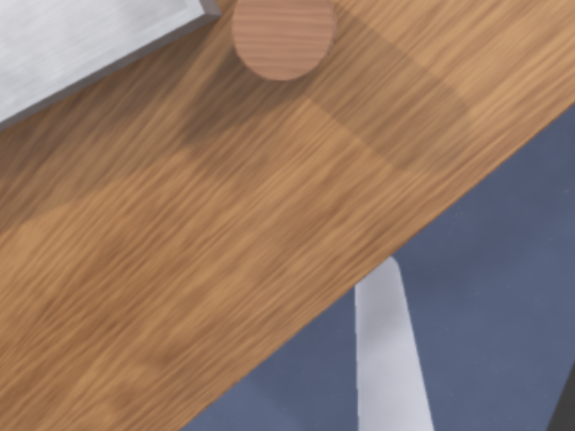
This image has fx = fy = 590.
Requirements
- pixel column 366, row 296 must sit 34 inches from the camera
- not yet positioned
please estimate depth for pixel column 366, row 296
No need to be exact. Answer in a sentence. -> The distance between the lens and pixel column 366, row 296 is 41 inches.
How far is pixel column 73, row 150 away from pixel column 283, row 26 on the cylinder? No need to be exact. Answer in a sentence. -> Between pixel column 283, row 26 on the cylinder and pixel column 73, row 150, the distance is 7 inches.
